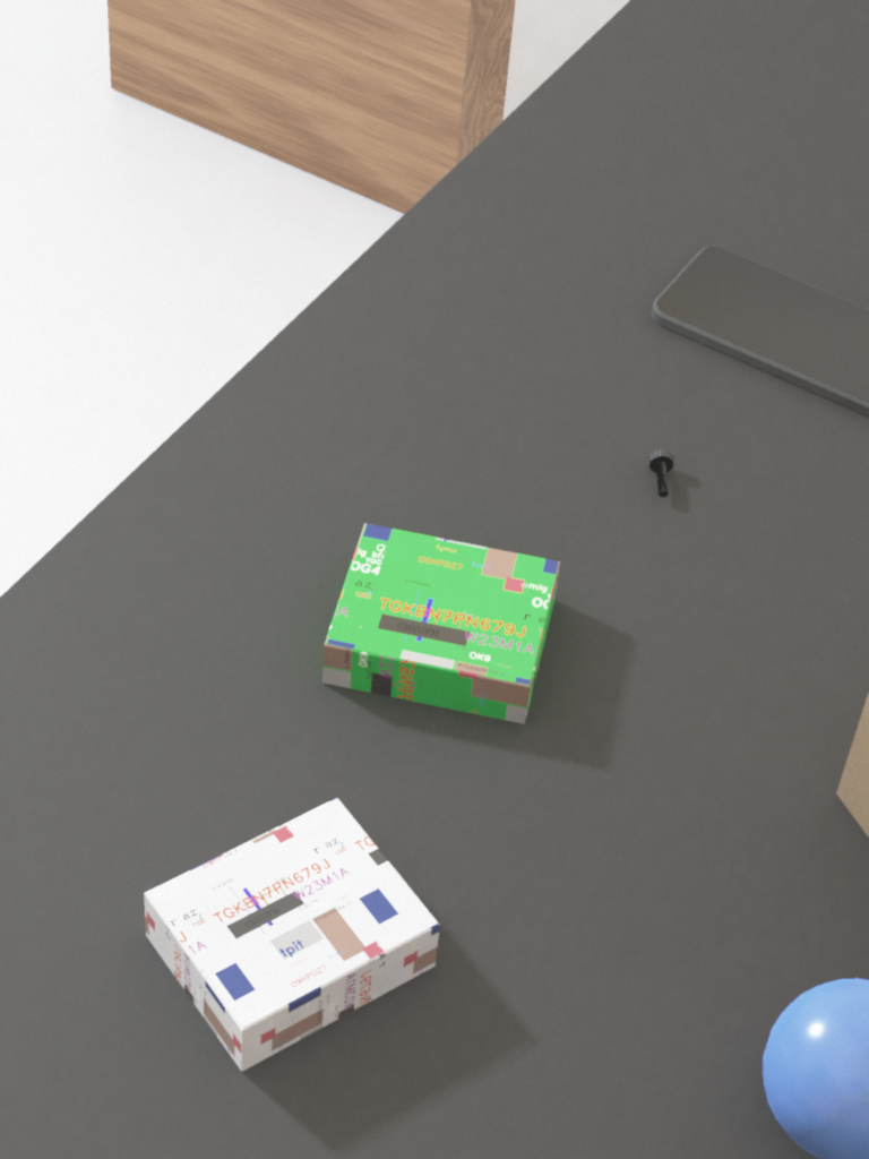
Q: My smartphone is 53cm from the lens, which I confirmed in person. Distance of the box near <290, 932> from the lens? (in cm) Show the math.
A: Physical size: about 9.2 cm
Edges: (182, 988), (395, 871)
Size in the image = sqrt((395 - 182)^2 + (988 - 871)^2) = 243 px
Focal length: about 2240 px
Depth = focal length * physical size / size in the image = 2240 * 9.2 / 243 = 84.8 cm
